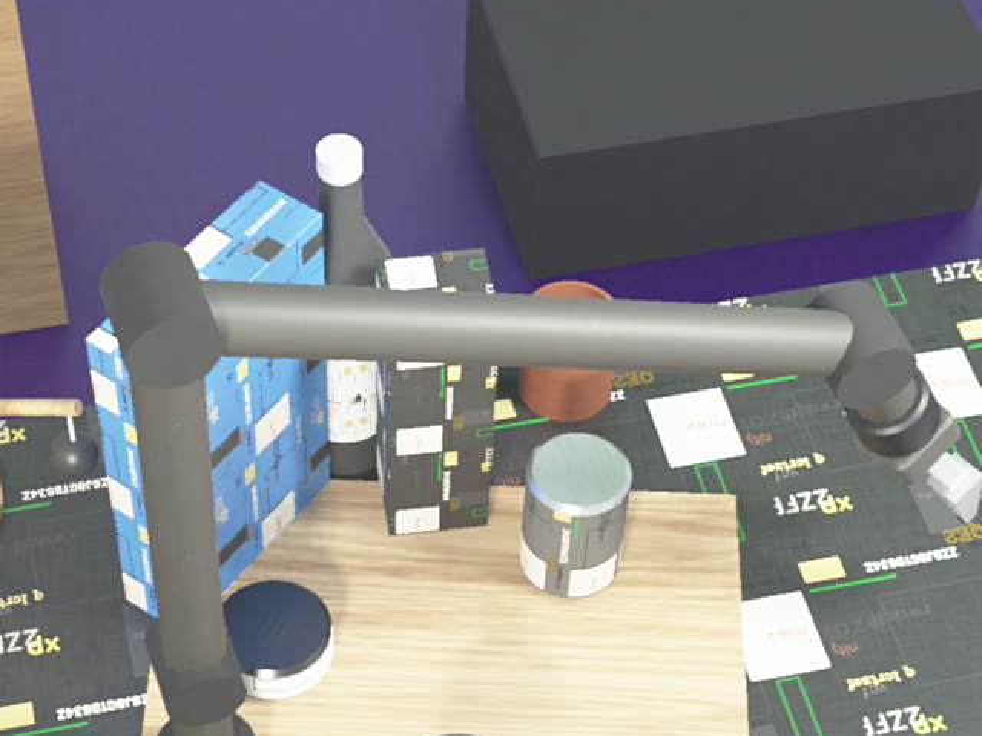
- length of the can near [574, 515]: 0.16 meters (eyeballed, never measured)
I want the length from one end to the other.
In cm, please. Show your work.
Depth ≈ 165.4 cm
Edge pixels: (563, 598), (583, 434)
Span in the image = √((583 − 563)² + (598 − 434)²) = 165 px
Focal length ≈ 2310 px
True span = depth × span in the image ÷ focal length = 165.4 × 165 ÷ 2310 = 11.8 cm
